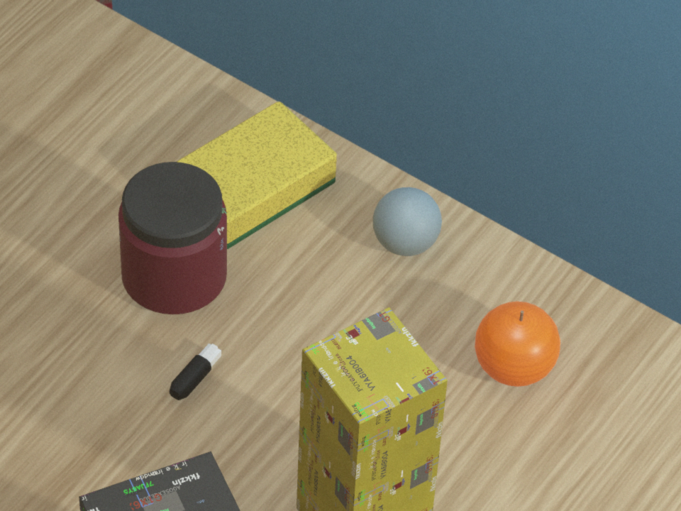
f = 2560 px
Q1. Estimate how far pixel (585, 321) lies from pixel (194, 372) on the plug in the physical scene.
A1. Measured in 3D, the distance from pixel (194, 372) on the plug to pixel (585, 321) is 0.31 m.

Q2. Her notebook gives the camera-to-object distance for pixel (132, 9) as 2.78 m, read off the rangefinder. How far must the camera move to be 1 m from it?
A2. It works out to 1.78 m.

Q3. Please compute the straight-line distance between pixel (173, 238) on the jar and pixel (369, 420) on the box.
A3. As the crow flies, pixel (173, 238) on the jar to pixel (369, 420) on the box is 0.29 m.

